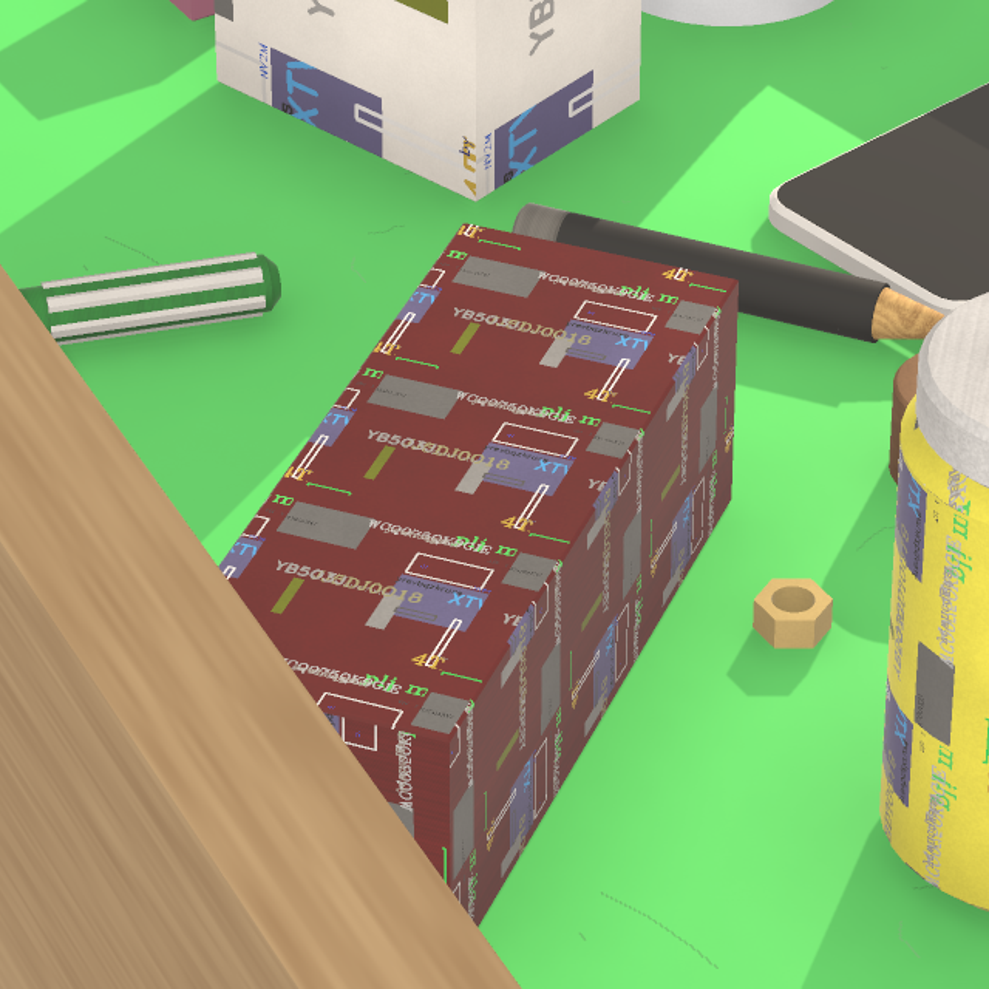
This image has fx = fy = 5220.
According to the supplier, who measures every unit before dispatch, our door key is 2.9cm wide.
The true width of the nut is 1.8cm.
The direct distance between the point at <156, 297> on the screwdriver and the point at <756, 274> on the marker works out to 15.2cm.
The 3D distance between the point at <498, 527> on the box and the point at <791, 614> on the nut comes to 9.9cm.
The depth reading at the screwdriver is 132.3cm.
